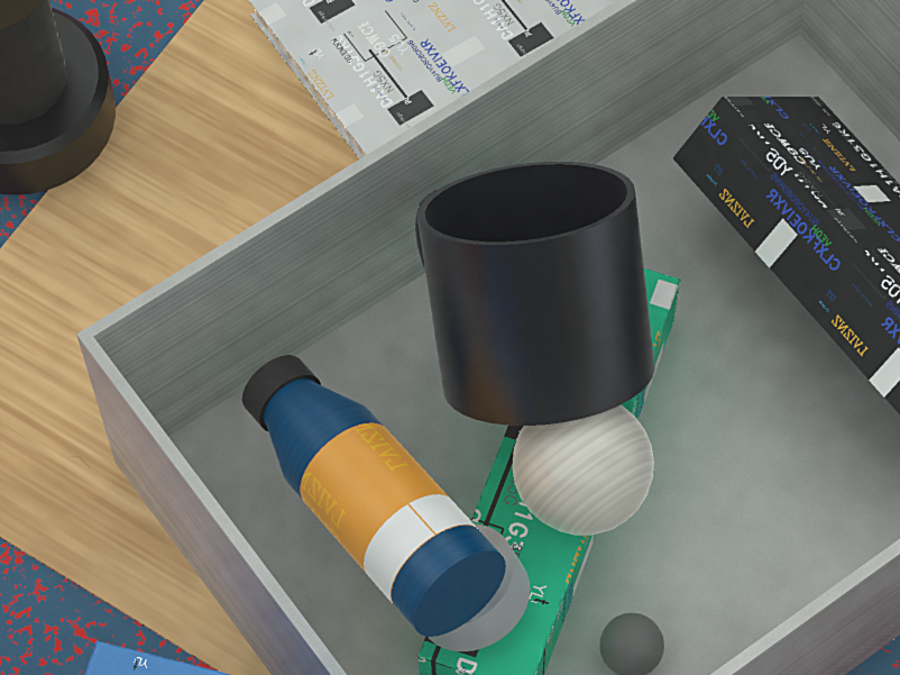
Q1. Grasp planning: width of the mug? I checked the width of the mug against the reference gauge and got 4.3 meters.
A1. That 4.3 meters doesn't fit this picture. I'd estimate 0.084 meters.

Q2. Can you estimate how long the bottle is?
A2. 0.135 meters

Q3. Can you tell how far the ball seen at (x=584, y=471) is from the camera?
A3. 1.031 meters

